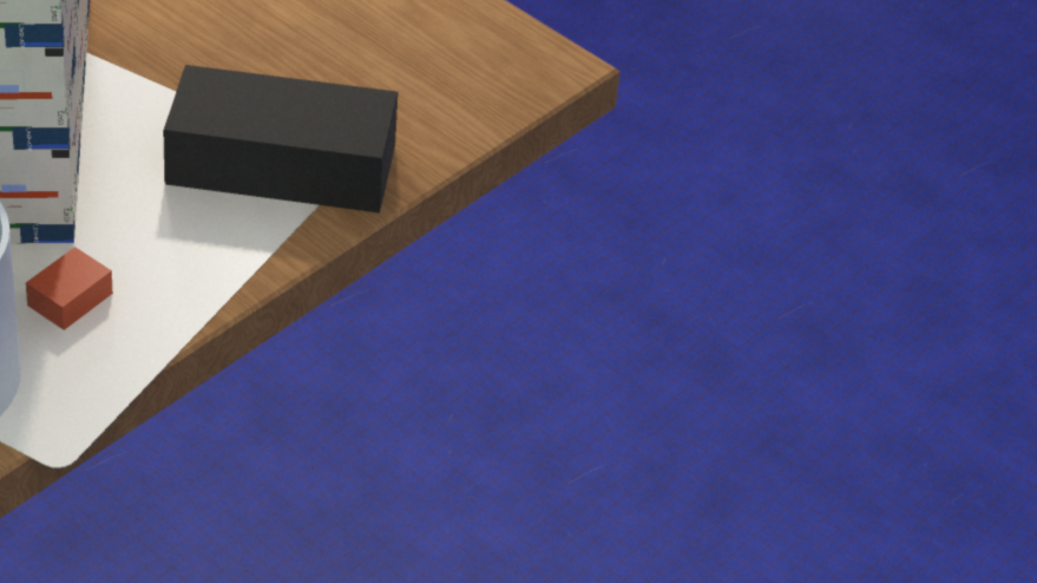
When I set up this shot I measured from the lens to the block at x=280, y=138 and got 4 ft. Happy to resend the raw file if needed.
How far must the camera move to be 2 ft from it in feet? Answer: 2 ft
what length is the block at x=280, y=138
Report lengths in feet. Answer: Roughly 0.4 ft
